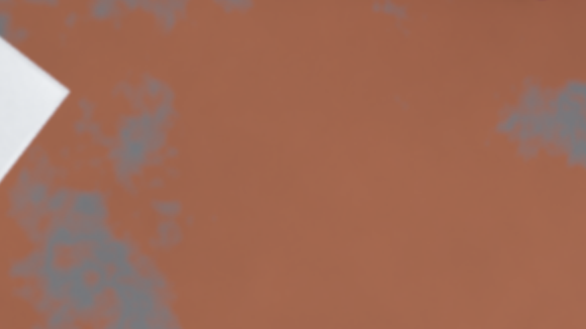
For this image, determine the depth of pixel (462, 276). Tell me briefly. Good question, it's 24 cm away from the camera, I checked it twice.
Pixel (462, 276) is at a depth of 24 cm.
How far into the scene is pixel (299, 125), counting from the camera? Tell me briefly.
Pixel (299, 125) sits 22.2 cm from the camera.
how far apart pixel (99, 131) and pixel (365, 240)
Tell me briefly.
In the real scene, pixel (99, 131) and pixel (365, 240) are separated by 7.2 cm, point to point.
